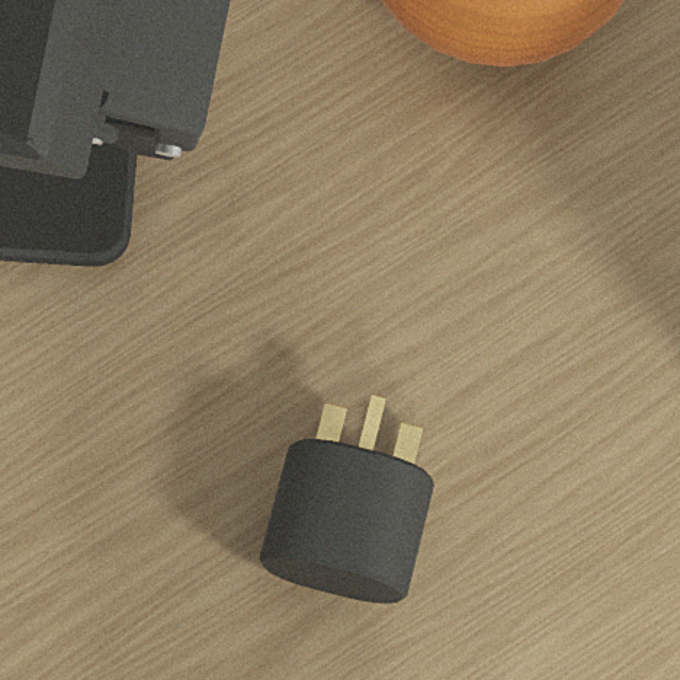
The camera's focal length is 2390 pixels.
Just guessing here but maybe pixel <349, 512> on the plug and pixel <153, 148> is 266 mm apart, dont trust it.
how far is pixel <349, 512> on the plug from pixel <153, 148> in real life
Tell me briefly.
Around 199 mm.
